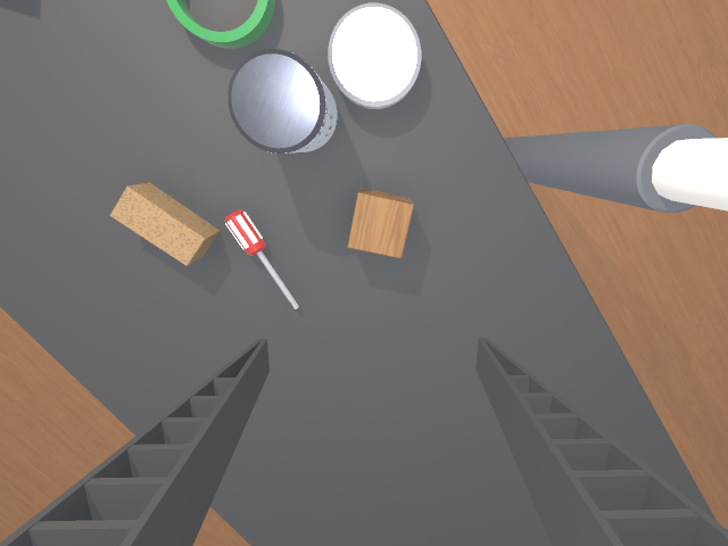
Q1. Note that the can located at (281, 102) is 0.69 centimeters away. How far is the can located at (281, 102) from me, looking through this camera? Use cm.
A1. Roughly 31.2 centimeters. The 0.69 centimeters figure must have the wrong number or unit.

